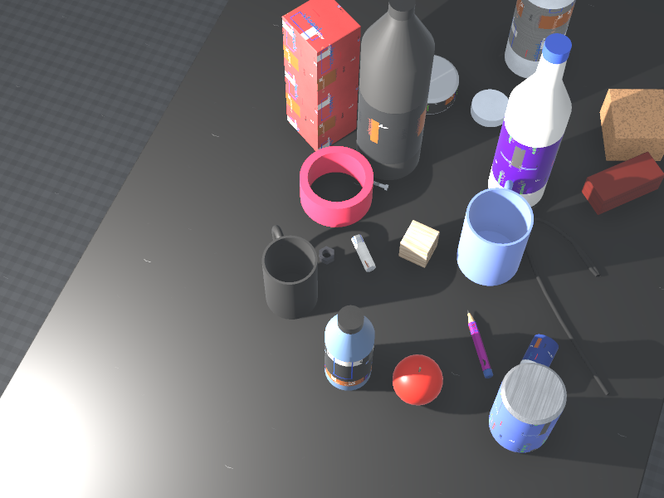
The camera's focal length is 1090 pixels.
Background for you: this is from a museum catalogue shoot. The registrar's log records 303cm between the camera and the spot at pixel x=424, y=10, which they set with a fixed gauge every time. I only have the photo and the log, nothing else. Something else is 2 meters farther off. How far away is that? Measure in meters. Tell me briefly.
That comes to 5.03 meters.
